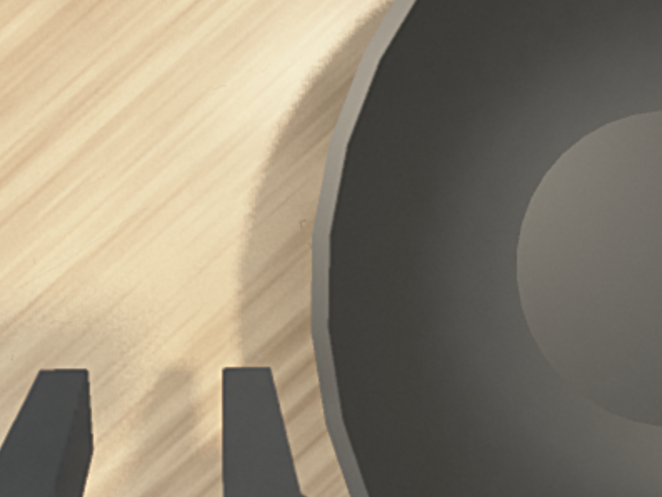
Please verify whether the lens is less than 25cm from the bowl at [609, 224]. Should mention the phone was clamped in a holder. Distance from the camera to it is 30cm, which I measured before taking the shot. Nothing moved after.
no
